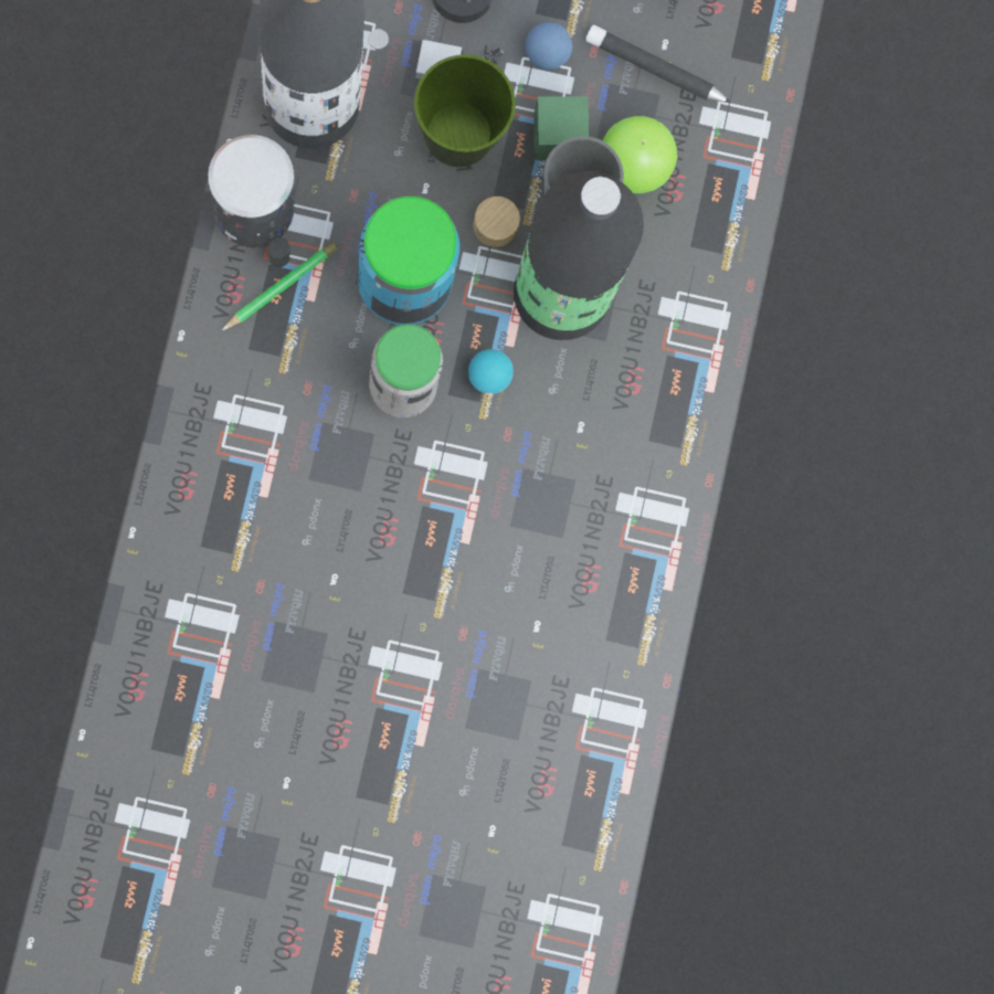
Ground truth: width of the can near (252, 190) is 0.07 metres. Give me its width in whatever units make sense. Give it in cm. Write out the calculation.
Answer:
Actual size = 7.0 cm, as given
There's nothing to calculate: the width is 7.0 cm.
